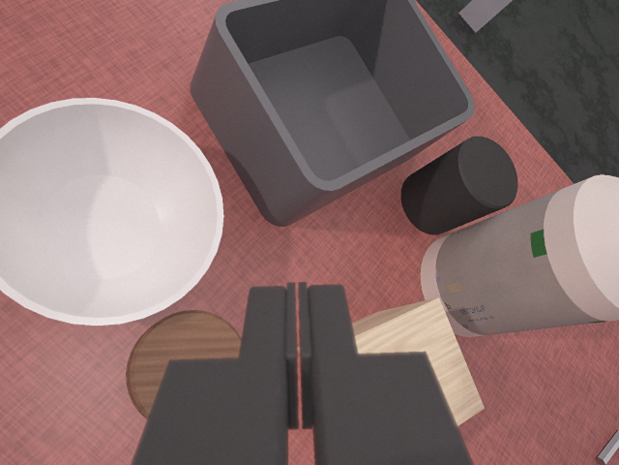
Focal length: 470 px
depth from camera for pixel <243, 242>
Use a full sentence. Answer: Relative to the camera, pixel <243, 242> sits at a depth of 25.8 cm.
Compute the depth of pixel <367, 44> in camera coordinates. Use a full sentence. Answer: Pixel <367, 44> has a depth from the camera of 32 cm.
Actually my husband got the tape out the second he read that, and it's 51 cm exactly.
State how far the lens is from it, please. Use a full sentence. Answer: Pixel <367, 44> has a depth from the camera of 51 cm.
